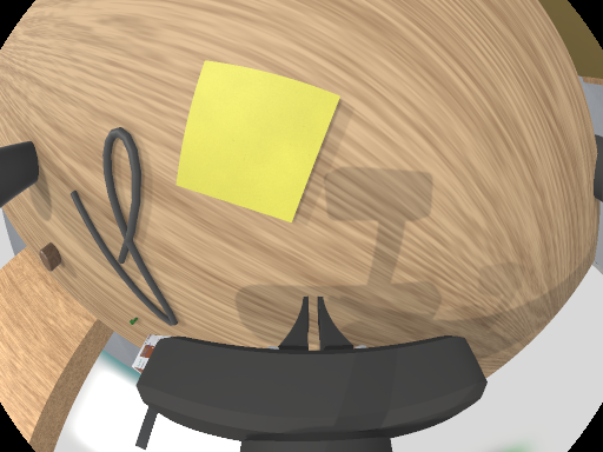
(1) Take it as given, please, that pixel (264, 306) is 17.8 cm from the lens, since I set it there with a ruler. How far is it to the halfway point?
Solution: 8.9 cm
